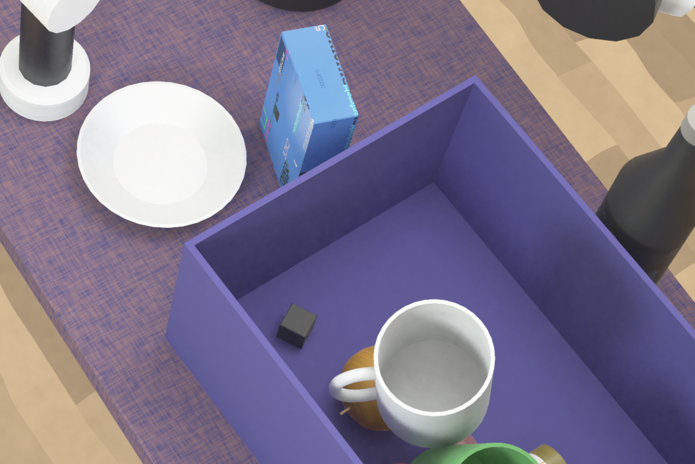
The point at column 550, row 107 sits 2.76 meters from the camera.
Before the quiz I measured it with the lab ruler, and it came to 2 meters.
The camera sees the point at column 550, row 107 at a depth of 2 meters.
